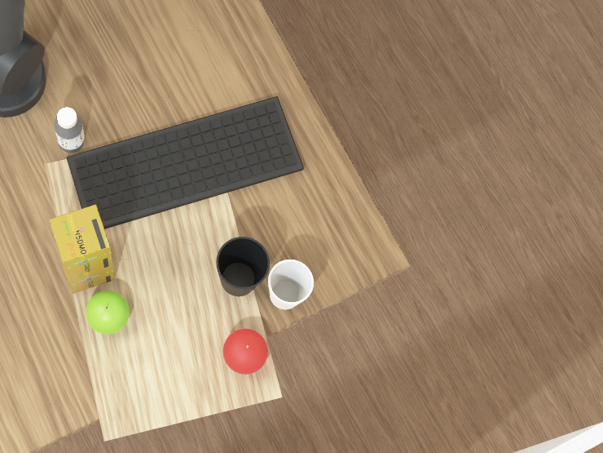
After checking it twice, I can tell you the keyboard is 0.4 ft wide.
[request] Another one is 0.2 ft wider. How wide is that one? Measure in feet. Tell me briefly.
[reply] That comes to 0.6 ft.
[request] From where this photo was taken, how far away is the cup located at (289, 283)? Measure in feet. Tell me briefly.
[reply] Depth: 5.7 ft.
